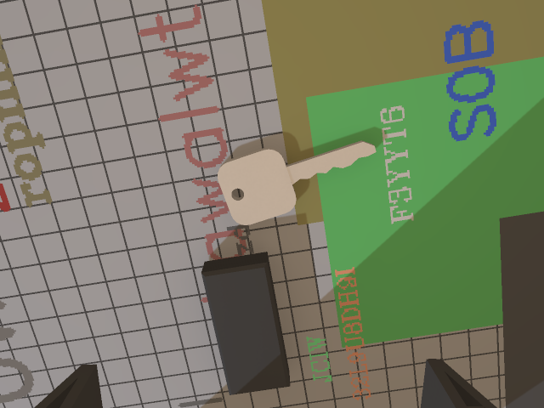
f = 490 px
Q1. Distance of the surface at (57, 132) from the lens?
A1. Approximately 152 mm

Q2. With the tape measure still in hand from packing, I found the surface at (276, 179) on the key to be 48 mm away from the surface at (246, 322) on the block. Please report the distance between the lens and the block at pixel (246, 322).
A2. Approximately 161 mm

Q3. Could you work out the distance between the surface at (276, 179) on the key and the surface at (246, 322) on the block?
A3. 48 mm

